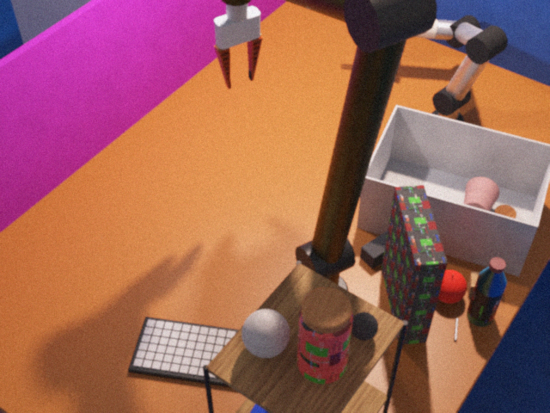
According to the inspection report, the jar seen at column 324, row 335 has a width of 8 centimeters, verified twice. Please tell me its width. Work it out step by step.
Physical size = 8.0 cm (as stated)
There's nothing to calculate: the width is 8.0 cm.
